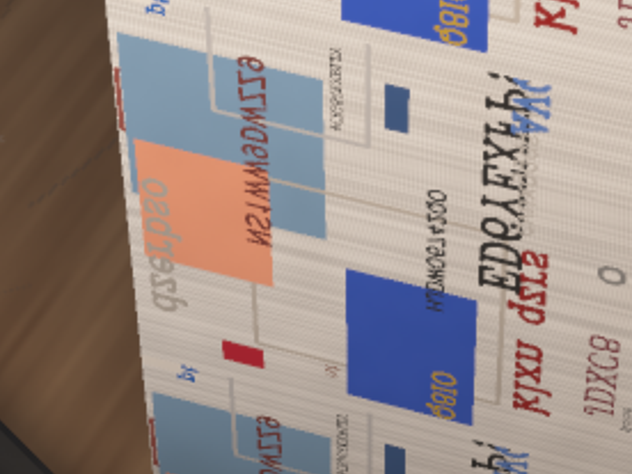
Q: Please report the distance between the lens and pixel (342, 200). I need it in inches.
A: The distance from the camera to pixel (342, 200) is 15.3 in.
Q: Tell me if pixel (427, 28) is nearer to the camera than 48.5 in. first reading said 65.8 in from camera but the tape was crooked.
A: Yes
